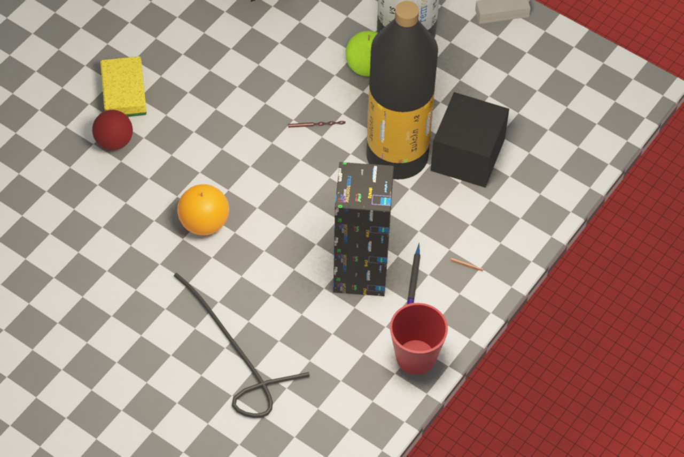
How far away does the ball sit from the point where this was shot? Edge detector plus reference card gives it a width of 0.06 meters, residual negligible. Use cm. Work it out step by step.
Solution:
True size = 6.0 cm (as stated)
Opposite edges: (92, 130), (132, 130)
Size in pixels = 132 - 92 = 40 px
Focal length ~ 1820 px
Depth = focal length * true size / size in pixels = 1820 * 6.0 / 40 = 273.0 cm
